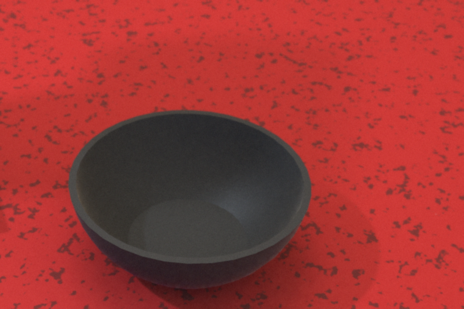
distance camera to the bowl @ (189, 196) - 0.38 meters
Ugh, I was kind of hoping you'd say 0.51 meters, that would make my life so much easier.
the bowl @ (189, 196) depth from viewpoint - 0.38 meters
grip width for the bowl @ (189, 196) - 0.09 meters
